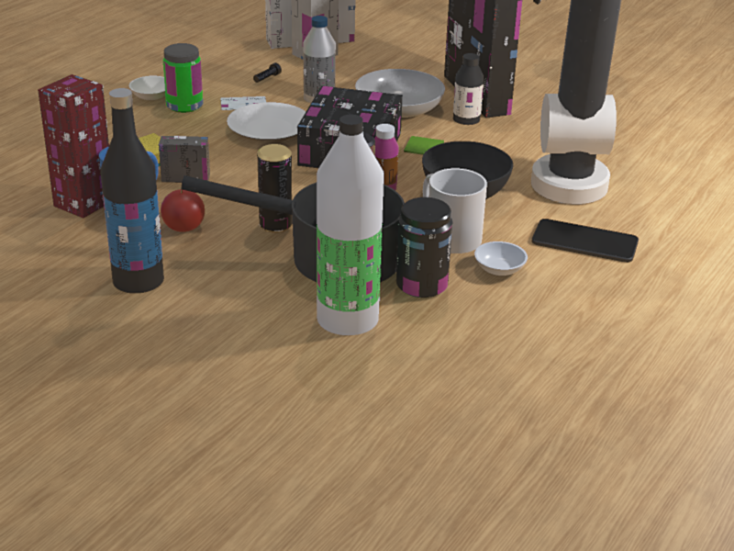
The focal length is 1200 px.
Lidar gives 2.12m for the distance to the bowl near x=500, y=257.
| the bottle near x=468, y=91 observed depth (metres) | 2.53 |
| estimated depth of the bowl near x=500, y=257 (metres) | 2.12 |
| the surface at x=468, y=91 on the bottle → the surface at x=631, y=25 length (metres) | 0.77 |
